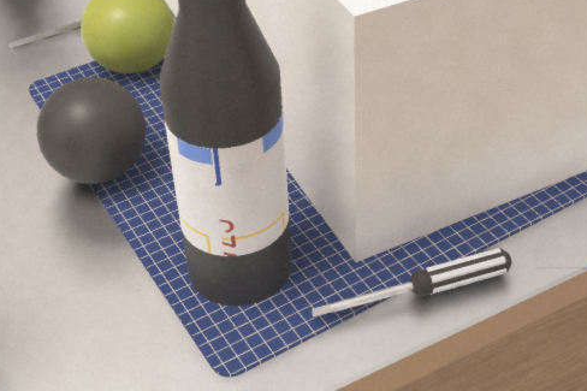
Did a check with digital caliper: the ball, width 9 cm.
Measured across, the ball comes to 9 cm.
